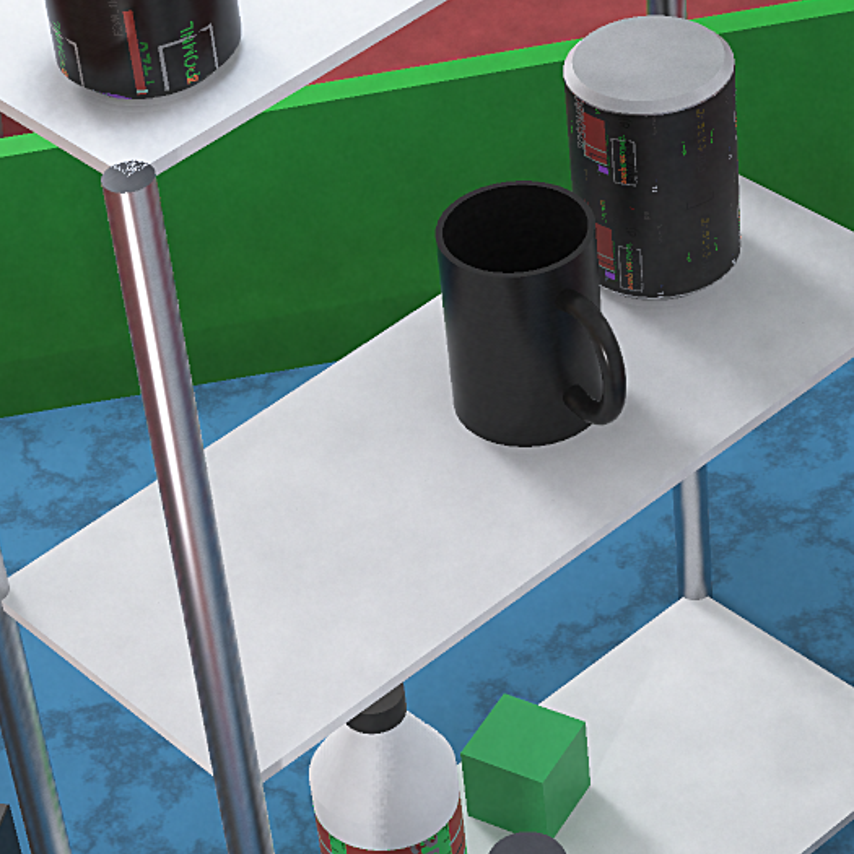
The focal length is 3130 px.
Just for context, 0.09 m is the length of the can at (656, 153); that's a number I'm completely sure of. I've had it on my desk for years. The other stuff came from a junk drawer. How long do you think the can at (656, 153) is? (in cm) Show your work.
Actual span = 9.0 cm (from the question)
No estimate is needed, so the answer is 9.0 cm.
